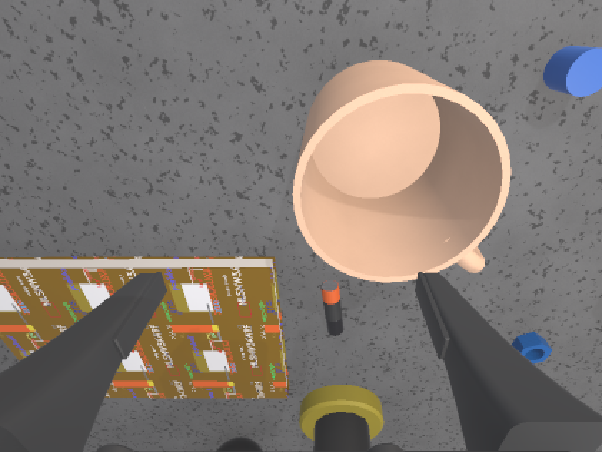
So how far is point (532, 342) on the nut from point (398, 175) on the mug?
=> 202 millimeters
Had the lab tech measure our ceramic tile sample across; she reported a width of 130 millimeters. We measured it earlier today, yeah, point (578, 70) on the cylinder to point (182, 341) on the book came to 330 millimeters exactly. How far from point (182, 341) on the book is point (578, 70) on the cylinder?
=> 330 millimeters
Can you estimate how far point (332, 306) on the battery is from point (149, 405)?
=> 266 millimeters
